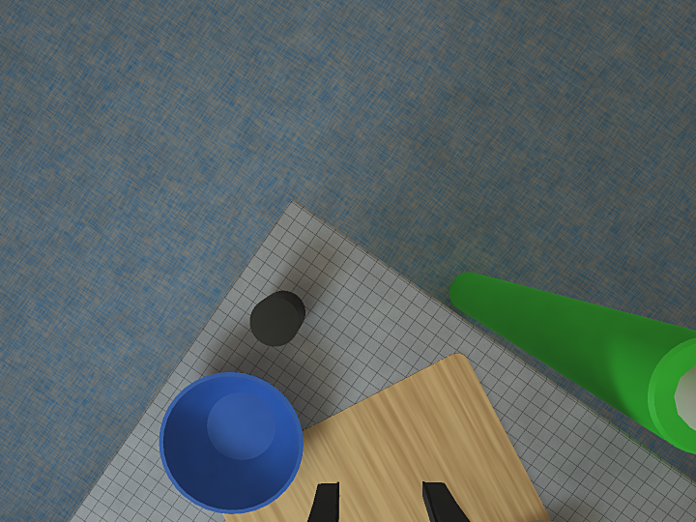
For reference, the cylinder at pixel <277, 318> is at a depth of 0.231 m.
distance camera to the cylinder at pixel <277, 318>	0.231 m
